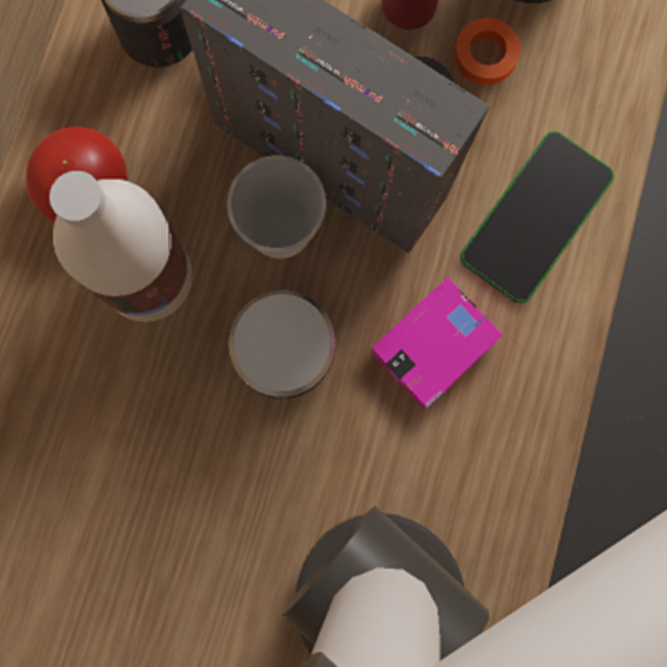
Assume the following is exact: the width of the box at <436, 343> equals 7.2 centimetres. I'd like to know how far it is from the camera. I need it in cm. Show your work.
Real size = 7.2 cm, as given
Opposite edges: (396, 380), (475, 306)
Apparent size = √((475 − 396)² + (380 − 306)²) = 108 px
Focal length ≈ 1190 px
Distance from the camera = focal length × real size / apparent size = 1190 × 7.2 / 108 = 79.3 cm
